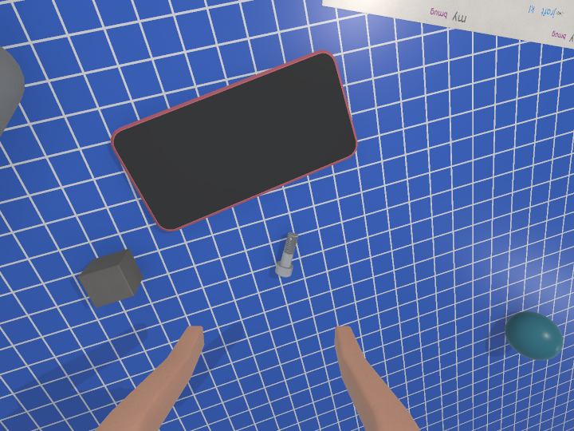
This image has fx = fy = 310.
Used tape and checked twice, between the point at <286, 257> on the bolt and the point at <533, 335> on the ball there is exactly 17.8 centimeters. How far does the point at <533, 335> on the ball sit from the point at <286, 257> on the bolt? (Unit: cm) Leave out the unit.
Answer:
17.8
